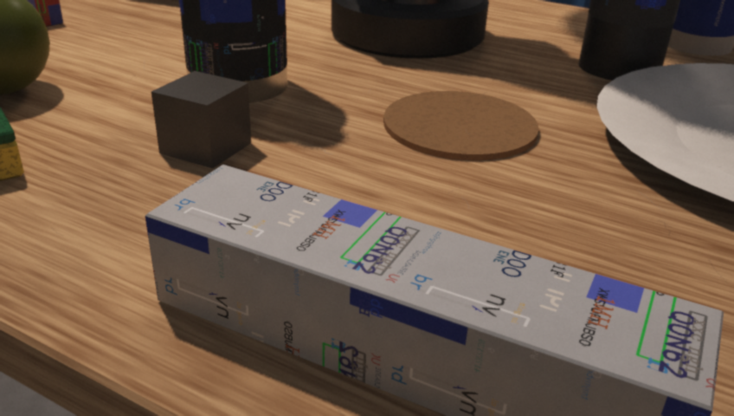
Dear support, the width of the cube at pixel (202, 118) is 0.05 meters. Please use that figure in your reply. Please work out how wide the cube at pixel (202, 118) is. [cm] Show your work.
True span = 5.0 cm (given)
There's nothing to calculate: the width is 5.0 cm.
